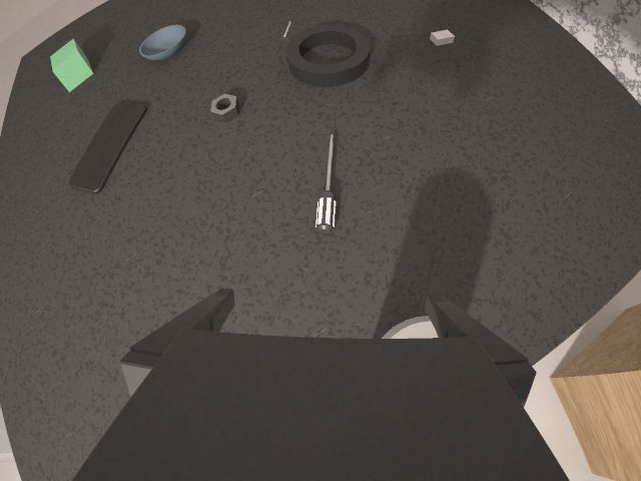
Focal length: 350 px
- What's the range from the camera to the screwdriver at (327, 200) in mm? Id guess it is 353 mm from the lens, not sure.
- about 339 mm
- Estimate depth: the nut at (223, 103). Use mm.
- about 413 mm
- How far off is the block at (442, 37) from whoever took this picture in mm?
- about 429 mm
